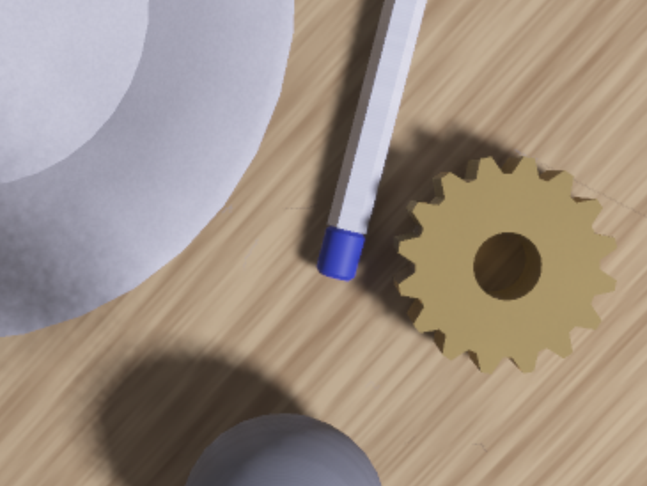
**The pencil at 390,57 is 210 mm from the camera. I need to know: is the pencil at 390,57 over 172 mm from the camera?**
yes

